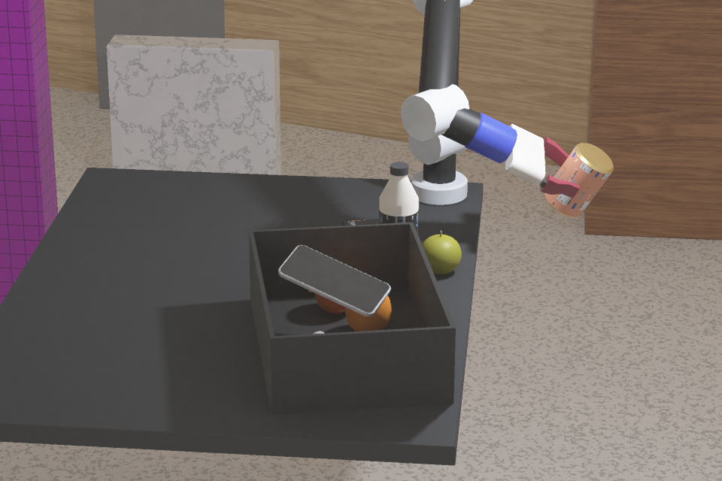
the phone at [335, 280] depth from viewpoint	9.3 ft
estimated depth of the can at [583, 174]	10.2 ft
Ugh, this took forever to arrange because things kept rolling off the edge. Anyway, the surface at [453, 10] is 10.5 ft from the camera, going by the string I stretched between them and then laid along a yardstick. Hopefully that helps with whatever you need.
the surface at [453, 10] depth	10.5 ft
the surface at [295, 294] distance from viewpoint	9.9 ft
